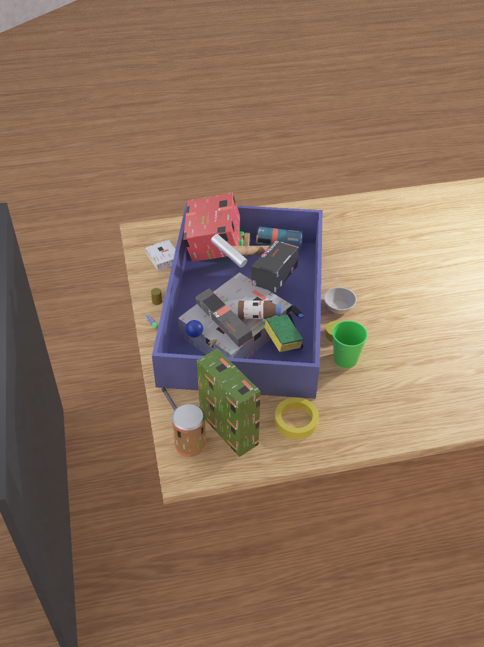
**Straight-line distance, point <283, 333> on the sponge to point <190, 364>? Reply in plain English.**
I get 0.25 m.

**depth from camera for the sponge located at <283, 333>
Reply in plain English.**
It's about 1.88 m away.

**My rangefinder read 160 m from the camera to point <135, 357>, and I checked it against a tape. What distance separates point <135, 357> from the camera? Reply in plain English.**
Roughly 3.1 m. The 160 m figure must have the wrong number or unit.

